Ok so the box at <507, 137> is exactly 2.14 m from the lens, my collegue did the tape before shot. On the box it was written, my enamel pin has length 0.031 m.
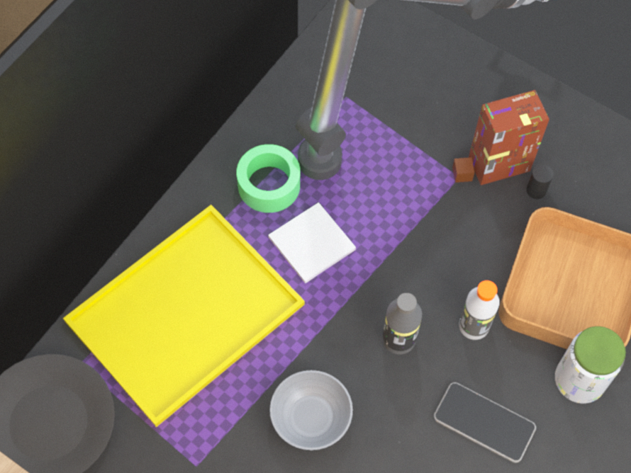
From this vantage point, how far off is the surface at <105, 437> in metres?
~2.03 m

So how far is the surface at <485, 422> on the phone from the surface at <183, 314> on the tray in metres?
~0.59 m

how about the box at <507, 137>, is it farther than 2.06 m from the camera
Yes

